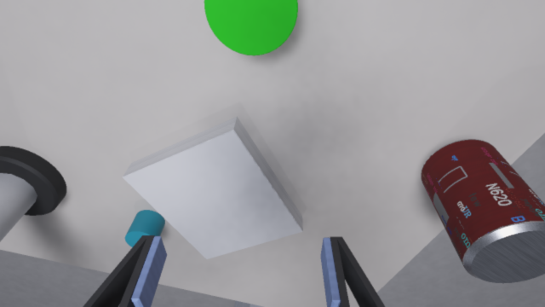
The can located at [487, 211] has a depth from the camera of 23.9cm.
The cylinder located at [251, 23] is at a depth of 21.2cm.
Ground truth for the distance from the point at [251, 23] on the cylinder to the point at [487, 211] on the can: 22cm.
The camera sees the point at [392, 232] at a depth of 38.9cm.
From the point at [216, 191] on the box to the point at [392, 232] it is 22.2cm.
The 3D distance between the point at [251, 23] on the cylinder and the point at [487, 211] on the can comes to 22cm.
